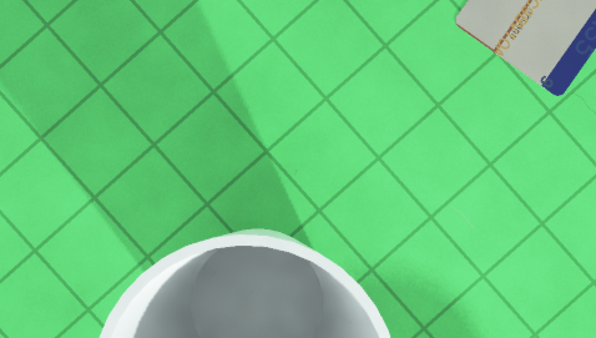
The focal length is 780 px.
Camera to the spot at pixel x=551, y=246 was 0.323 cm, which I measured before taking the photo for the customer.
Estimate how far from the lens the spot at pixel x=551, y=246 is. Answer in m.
Roughly 0.323 m. The 0.323 cm figure must have the wrong number or unit.

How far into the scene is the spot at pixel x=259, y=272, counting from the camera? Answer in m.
0.317 m.

